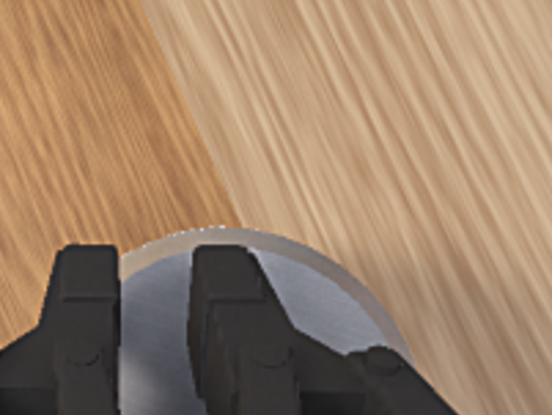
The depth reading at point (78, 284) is 11.7 cm.
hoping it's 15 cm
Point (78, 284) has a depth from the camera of 11.7 cm.
